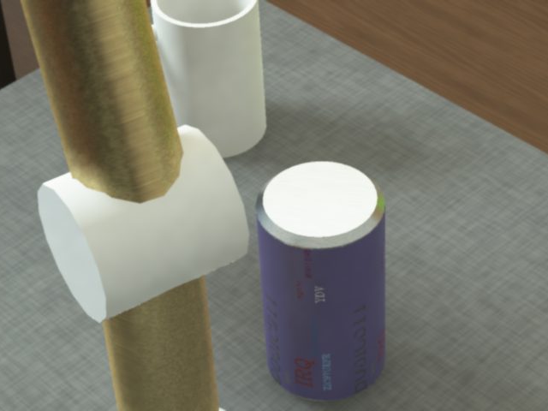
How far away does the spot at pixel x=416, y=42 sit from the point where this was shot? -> Maybe 2432mm.
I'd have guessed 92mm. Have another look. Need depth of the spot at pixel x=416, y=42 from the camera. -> It's about 2432mm away.
